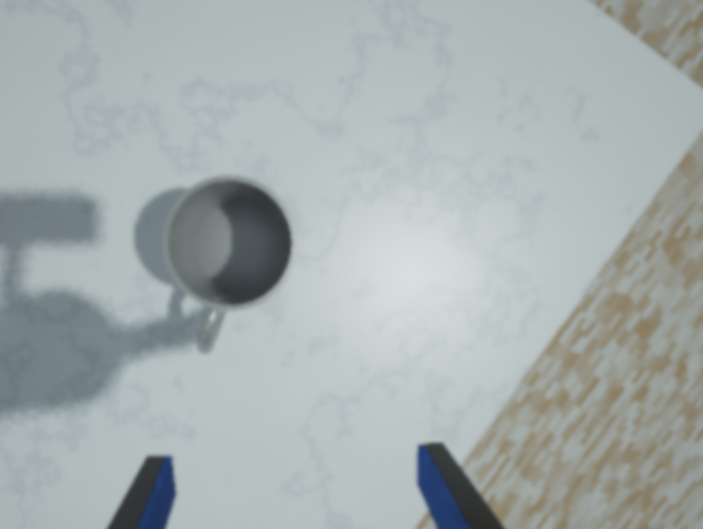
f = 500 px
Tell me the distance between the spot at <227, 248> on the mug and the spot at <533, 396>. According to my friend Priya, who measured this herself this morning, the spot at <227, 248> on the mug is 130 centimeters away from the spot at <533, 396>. 130 centimeters
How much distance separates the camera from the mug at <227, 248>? 44.1 centimeters
